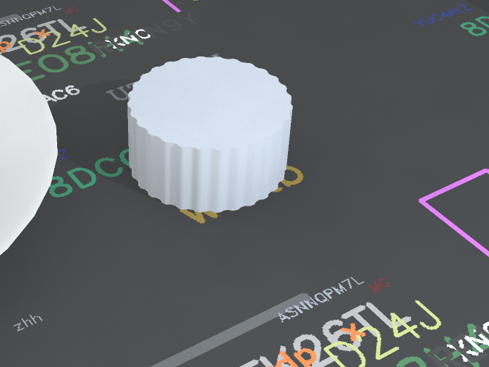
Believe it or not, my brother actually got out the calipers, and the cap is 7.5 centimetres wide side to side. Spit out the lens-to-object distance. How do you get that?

Real span = 7.5 cm (given)
Edge pixels: (128, 131), (289, 137)
Span in the image = sqrt((289 - 128)**2 + (137 - 131)**2) = 161 px
Focal length ~ 1020 px
Depth = focal length * real span / span in the image = 1020 * 7.5 / 161 = 47.5 cm
